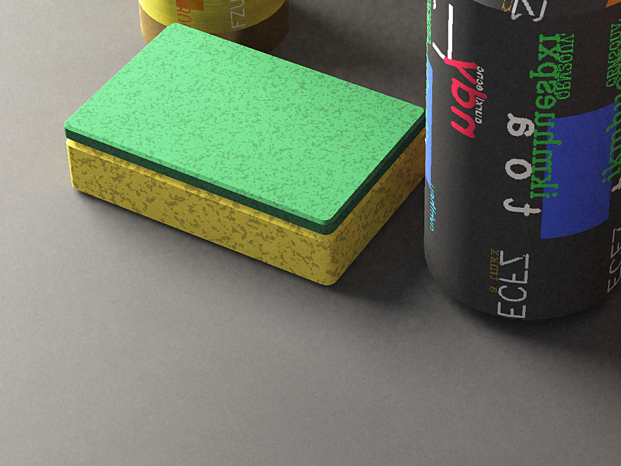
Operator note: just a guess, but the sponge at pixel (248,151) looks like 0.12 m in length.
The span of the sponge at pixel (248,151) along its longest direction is 0.1 m.
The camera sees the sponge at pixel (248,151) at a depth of 0.64 m.
